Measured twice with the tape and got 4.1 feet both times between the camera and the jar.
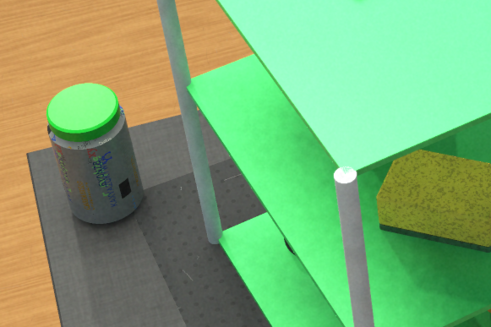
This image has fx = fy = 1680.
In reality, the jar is 0.2 feet wide.
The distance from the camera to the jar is 4.1 feet.
